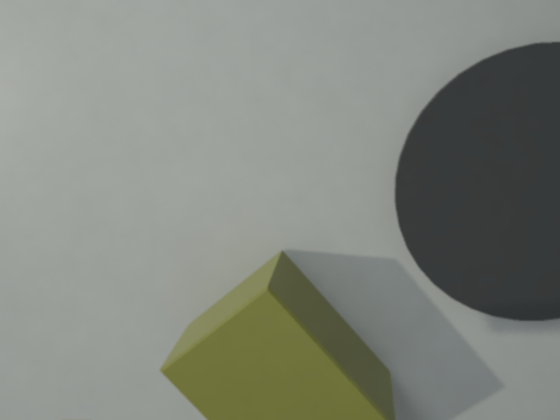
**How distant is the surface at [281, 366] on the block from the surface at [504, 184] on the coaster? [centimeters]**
approx. 9.5 centimetres

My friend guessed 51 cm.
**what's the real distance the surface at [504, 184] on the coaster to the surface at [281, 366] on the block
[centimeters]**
approx. 9.5 centimetres

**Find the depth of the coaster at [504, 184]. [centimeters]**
approx. 17.9 centimetres

